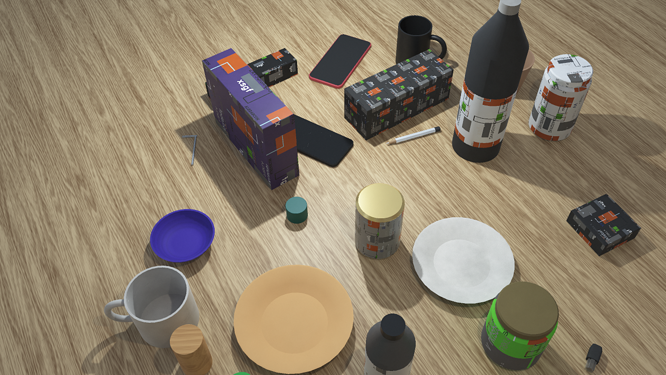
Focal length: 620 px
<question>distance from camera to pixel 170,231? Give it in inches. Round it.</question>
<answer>41</answer>
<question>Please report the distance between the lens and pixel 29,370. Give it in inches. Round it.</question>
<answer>35</answer>
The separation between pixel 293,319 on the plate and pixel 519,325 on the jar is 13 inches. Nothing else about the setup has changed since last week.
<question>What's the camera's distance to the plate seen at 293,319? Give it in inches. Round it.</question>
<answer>37</answer>
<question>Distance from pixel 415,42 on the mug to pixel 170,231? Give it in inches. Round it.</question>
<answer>24</answer>
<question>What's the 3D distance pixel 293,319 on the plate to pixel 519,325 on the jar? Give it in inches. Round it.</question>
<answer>13</answer>
